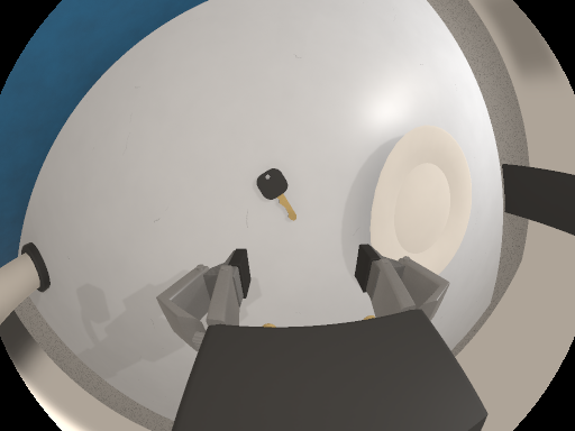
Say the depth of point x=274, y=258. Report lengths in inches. 7 inches
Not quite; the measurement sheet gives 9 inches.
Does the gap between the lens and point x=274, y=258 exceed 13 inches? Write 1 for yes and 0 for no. 0
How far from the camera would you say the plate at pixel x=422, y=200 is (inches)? 10 inches
